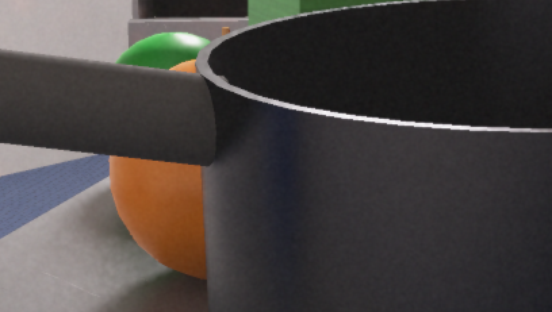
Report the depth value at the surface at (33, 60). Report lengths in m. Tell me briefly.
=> Estimated at 0.44 m.
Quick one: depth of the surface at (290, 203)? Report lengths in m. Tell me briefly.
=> About 0.422 m from the camera.
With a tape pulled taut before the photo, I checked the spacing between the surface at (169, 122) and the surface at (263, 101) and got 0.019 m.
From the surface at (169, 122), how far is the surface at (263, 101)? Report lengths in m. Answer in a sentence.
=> It comes to 0.019 m.
